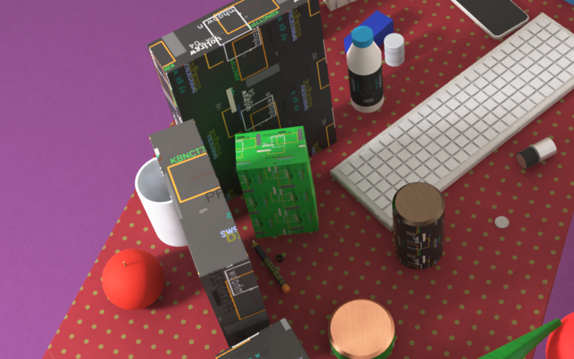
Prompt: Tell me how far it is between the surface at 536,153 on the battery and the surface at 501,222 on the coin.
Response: 11.3cm

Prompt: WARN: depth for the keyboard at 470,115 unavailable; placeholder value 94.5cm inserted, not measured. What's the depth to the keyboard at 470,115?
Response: 137.9cm

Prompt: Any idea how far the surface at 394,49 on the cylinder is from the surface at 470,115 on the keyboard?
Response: 15.7cm

